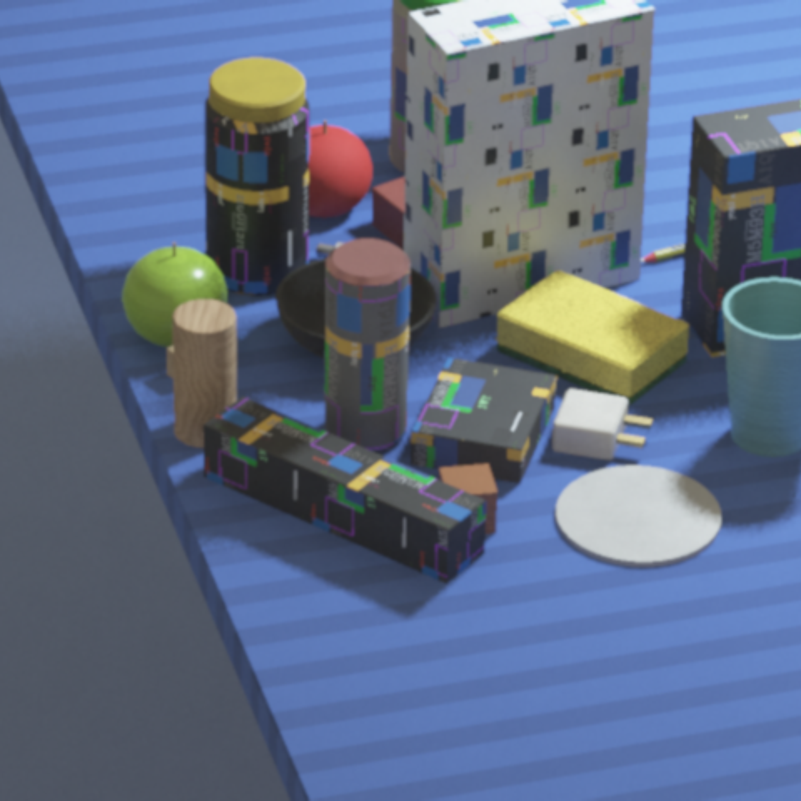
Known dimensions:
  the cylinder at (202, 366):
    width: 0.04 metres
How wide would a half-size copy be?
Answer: It works out to 0.02 metres.
